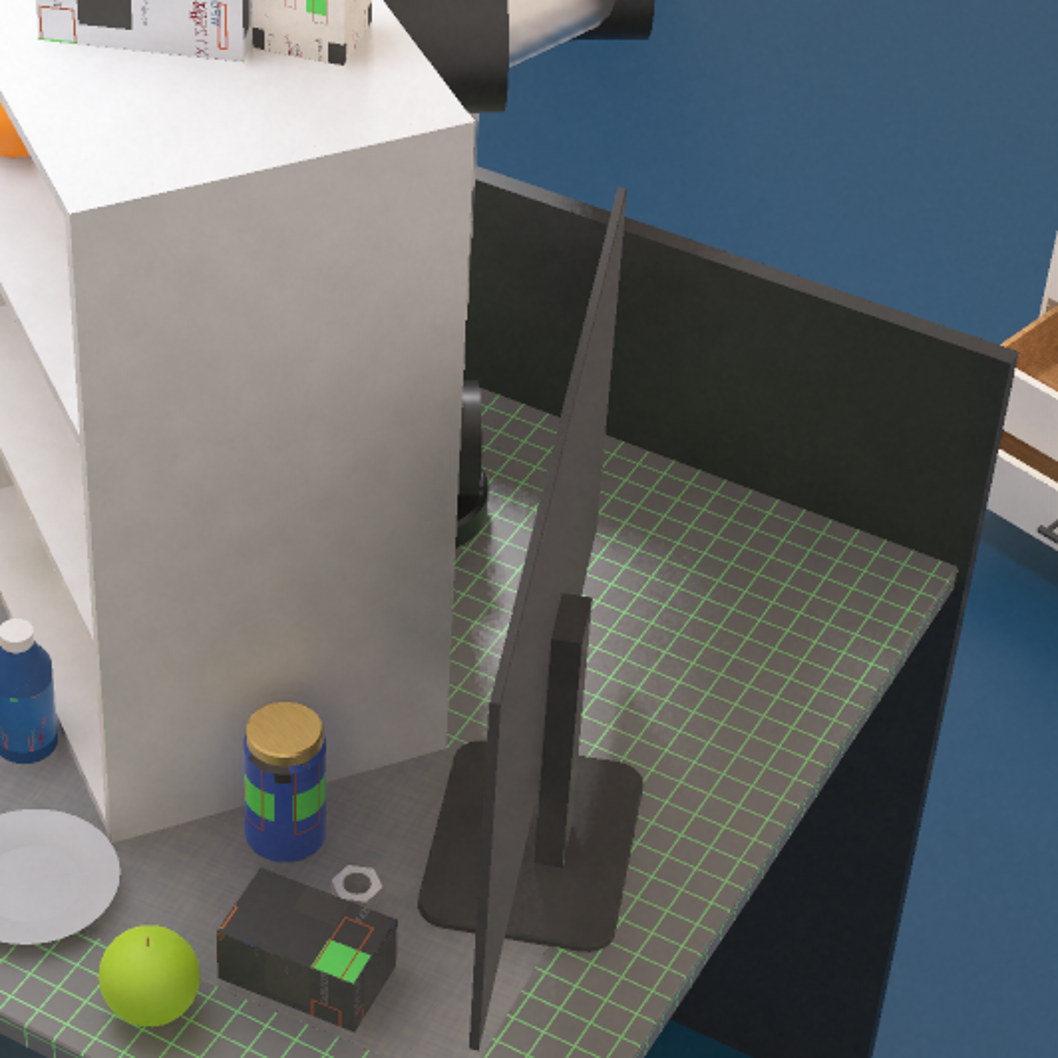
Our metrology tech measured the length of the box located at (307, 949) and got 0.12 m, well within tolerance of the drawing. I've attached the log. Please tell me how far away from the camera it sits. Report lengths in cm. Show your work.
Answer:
True span ≈ 12.0 cm (as stated)
Endpoints: (227, 916), (386, 980)
Apparent span = √((386 - 227)² + (980 - 916)²) = 171 px
Focal length ≈ 3000 px
Distance = focal length × true span / apparent span = 3000 × 12.0 / 171 = 210.5 cm
